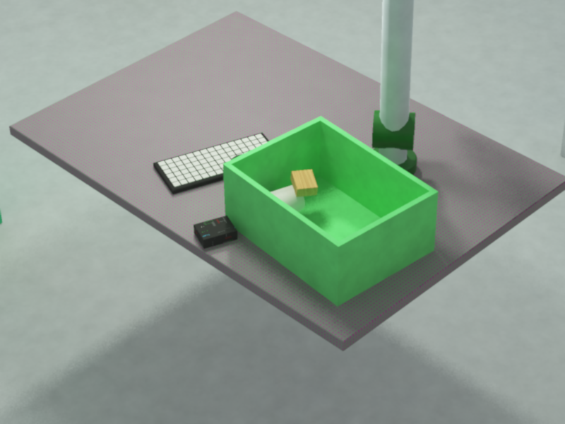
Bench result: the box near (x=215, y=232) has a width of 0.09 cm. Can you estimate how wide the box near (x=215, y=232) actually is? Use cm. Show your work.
0.09 cm can't be right, so I'll go by the picture.
Distance ≈ 342.3 cm
Endpoints: (196, 237), (234, 226)
Apparent size = √((234 - 196)² + (237 - 226)²) = 40 px
Focal length ≈ 1470 px
Actual size = distance · apparent size / focal length = 342.3 · 40 / 1470 = 9.3 cm
